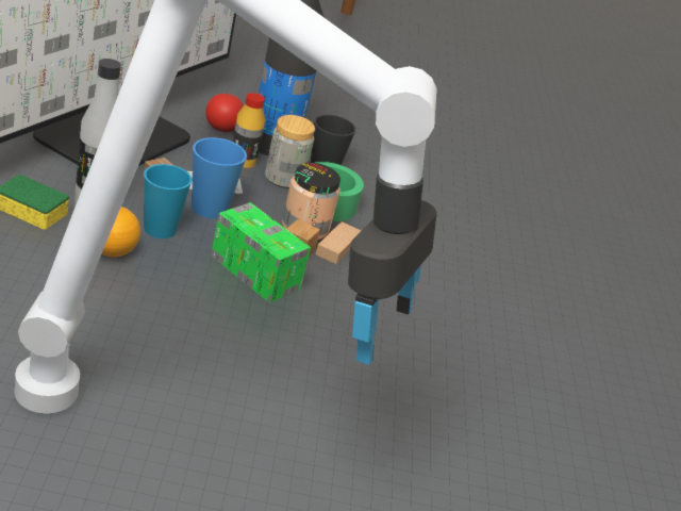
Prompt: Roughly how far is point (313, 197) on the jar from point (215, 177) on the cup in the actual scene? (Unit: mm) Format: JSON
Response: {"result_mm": 147}

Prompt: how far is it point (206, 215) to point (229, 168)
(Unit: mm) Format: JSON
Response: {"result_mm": 94}

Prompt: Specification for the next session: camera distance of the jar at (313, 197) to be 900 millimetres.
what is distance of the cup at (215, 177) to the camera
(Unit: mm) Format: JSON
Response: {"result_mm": 1448}

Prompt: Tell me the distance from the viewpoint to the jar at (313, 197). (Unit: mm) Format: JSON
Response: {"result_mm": 1460}

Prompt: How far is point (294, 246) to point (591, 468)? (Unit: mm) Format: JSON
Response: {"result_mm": 484}

